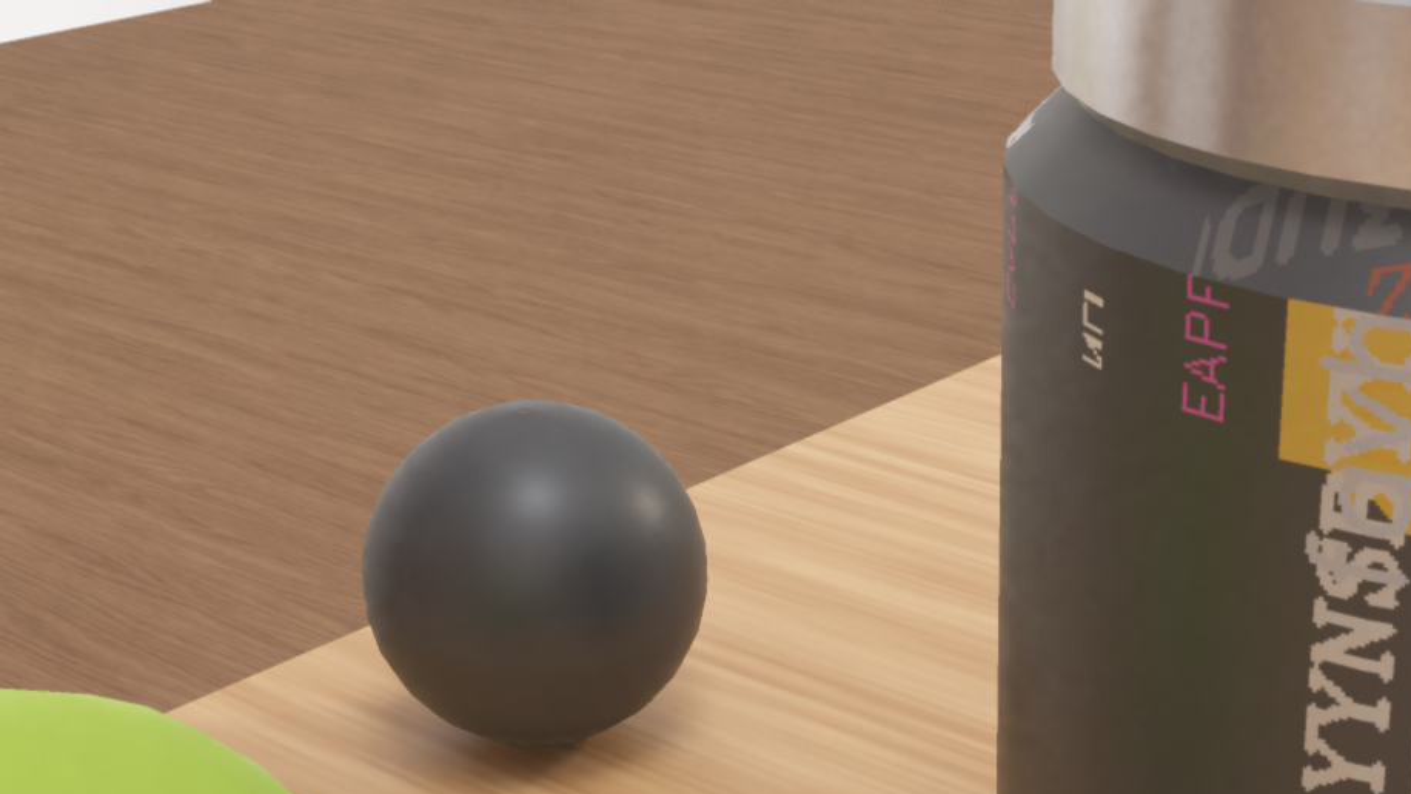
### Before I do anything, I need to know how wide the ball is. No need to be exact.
0.04 m

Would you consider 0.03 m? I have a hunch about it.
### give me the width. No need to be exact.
0.04 m

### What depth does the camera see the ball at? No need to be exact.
0.27 m

